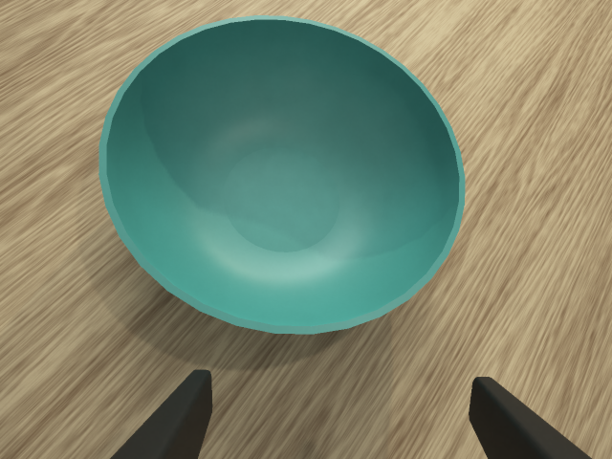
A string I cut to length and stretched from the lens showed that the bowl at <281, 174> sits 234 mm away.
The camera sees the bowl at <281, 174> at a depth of 234 mm.
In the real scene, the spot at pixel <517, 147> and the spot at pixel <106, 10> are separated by 289 mm, point to point.
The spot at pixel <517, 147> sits 278 mm from the camera.
